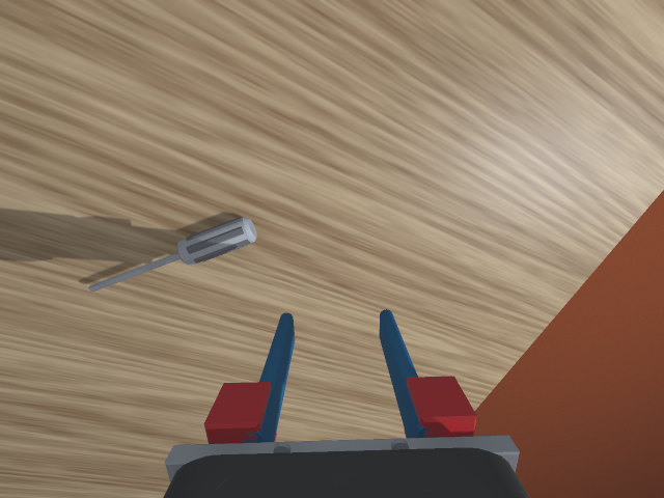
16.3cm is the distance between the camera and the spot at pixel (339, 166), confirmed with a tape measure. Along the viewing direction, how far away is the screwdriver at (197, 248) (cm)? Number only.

15.4

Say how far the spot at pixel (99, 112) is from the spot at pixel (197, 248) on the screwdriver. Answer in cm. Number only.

8

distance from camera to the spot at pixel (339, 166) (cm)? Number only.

16.3

